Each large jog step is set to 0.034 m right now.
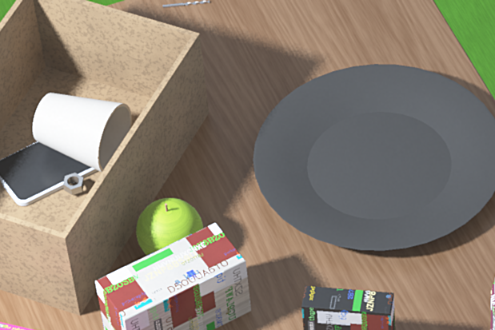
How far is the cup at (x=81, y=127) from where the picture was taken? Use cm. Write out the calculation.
True span ≈ 9.7 cm
Opposite edges: (40, 102), (121, 141)
Span in pixels = √((121 − 40)² + (141 − 102)²) = 90 px
Focal length ≈ 2530 px
Depth = focal length × true span / span in pixels = 2530 × 9.7 / 90 = 272.7 cm
